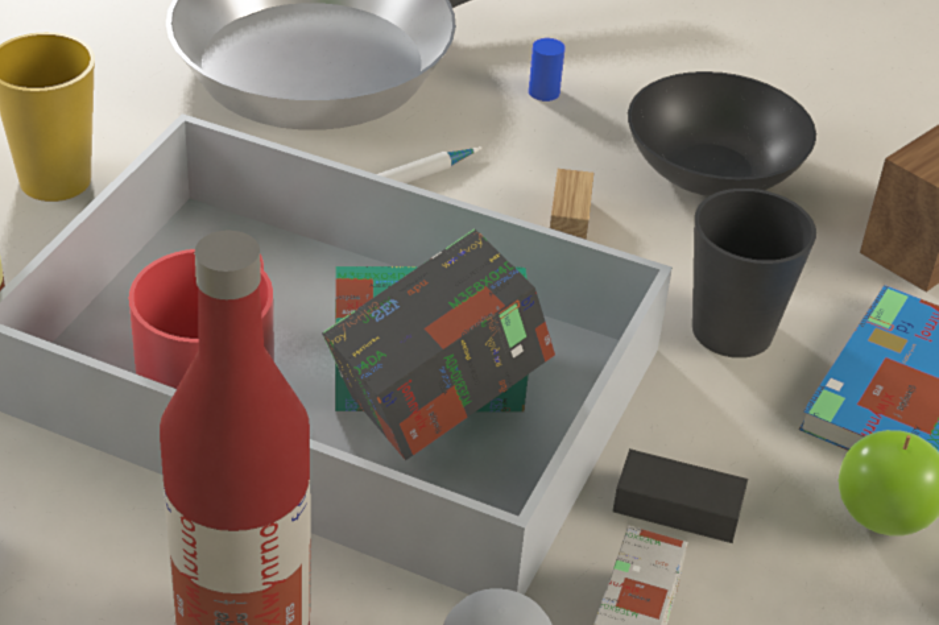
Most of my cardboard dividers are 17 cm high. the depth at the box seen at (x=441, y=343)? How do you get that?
Real span: about 12.8 cm
Edge pixels: (356, 401), (527, 281)
Span in the image = sqrt((527 - 356)^2 + (401 - 281)^2) = 209 px
Focal length: about 1720 px
Distance from the camera = focal length * real span / span in the image = 1720 * 12.8 / 209 = 105.3 cm
